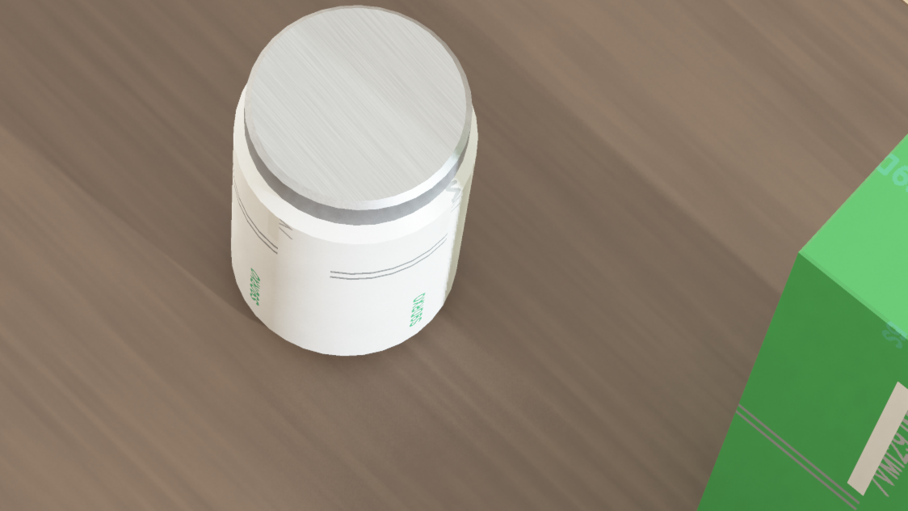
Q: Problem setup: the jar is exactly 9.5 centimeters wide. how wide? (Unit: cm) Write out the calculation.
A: Real size = 9.5 cm (as stated)
There's nothing to calculate: the width is 9.5 cm.
